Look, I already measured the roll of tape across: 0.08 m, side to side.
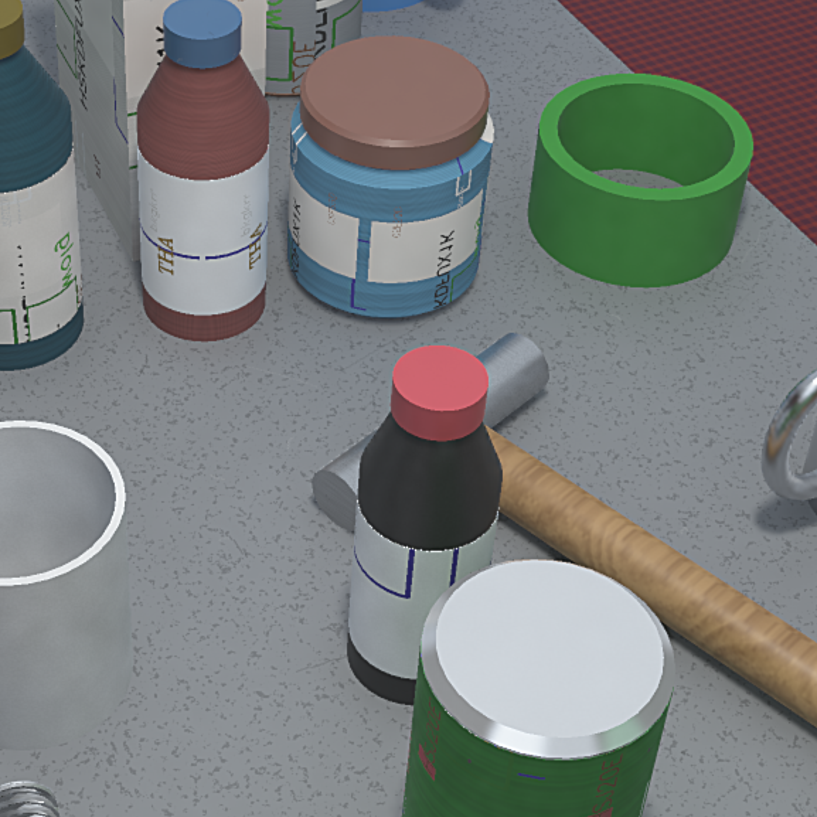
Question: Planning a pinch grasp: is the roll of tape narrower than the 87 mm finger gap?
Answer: yep

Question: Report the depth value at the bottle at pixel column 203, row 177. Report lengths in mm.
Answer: 708

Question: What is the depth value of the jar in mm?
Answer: 722

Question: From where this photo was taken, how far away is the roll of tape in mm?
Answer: 828

